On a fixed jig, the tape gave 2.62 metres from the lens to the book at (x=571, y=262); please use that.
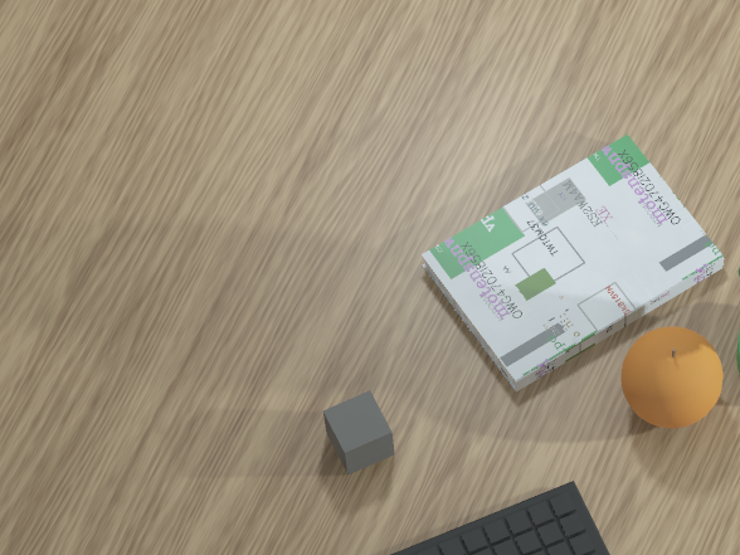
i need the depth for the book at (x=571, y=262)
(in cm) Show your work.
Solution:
Distance from the camera: about 262.0 cm, as given
There's nothing to calculate: the depth is 262.0 cm.
